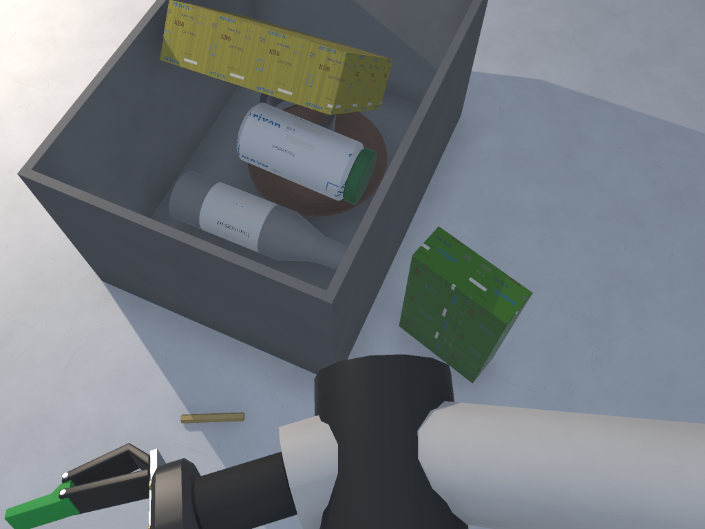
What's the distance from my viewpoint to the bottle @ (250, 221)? 0.738 metres.
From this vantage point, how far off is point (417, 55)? 0.81 metres.
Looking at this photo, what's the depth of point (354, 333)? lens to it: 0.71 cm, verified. That 0.71 cm doesn't fit this picture. I'd estimate 0.708 metres.
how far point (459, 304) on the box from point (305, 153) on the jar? 0.242 metres.
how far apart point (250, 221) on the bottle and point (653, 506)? 0.496 metres.
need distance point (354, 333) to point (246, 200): 0.195 metres.
